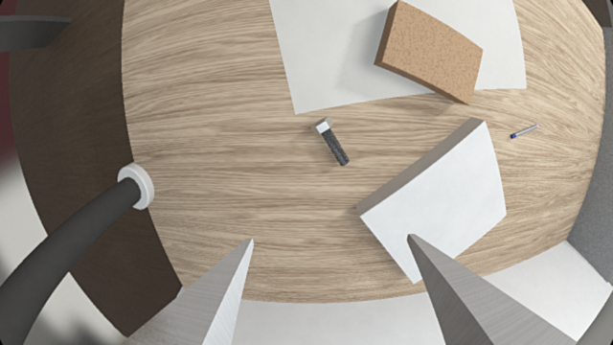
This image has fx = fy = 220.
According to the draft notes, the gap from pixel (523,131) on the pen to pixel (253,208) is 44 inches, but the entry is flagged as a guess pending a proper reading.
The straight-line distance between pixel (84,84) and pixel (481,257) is 86.6 inches.
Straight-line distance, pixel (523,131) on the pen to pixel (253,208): 21.2 inches.
